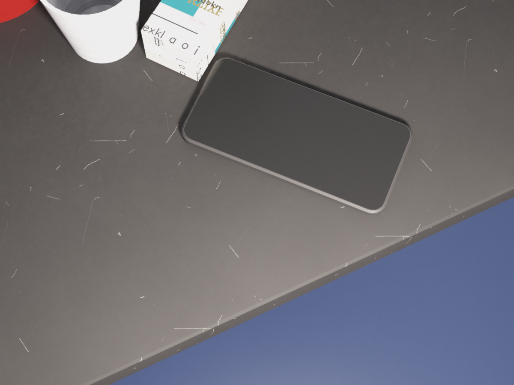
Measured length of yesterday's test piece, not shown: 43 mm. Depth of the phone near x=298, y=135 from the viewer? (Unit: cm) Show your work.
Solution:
True span ≈ 16.0 cm
Endpoints: (198, 94), (397, 174)
Span in the image = √((397 - 198)² + (174 - 94)²) = 214 px
Focal length ≈ 870 px
Depth = focal length × true span / span in the image = 870 × 16.0 / 214 = 65.0 cm
